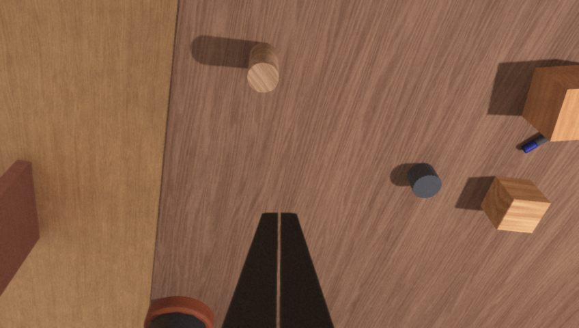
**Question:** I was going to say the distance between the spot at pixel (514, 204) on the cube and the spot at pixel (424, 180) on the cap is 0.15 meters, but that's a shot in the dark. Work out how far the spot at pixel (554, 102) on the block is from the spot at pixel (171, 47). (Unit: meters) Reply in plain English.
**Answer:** The segment joining the spot at pixel (554, 102) on the block and the spot at pixel (171, 47) has a length of 1.047 metres.

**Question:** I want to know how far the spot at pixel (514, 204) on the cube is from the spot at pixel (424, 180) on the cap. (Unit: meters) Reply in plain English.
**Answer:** The vector from the spot at pixel (514, 204) on the cube to the spot at pixel (424, 180) on the cap has a length of 0.093 metres.

